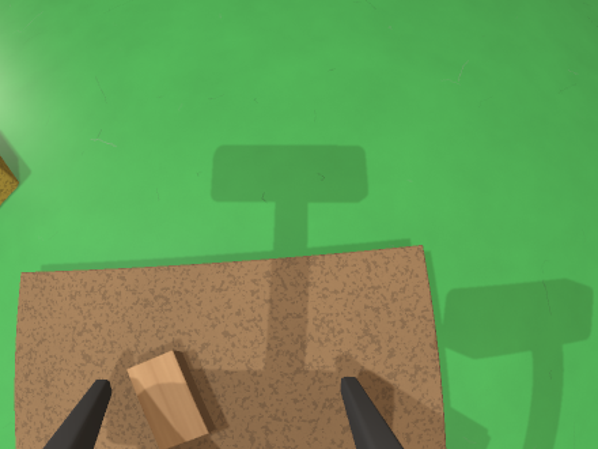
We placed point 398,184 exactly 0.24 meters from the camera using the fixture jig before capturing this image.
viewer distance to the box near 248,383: 0.17 meters
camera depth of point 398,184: 0.24 meters
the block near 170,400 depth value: 0.16 meters
